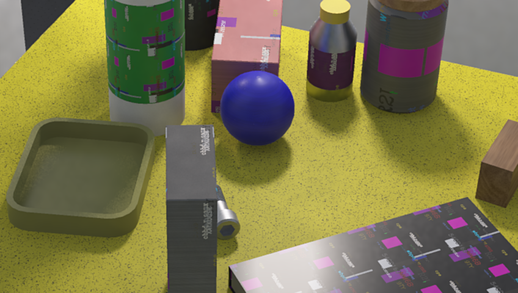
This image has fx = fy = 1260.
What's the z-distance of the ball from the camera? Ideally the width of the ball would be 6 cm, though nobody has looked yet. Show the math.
True size ≈ 7.2 cm
Endpoints: (231, 134), (283, 81)
Apparent size = sqrt((283 - 231)^2 + (134 - 81)^2) = 74 px
Distance from the camera = focal length * true size / apparent size = 1260 * 7.2 / 74 = 122.6 cm
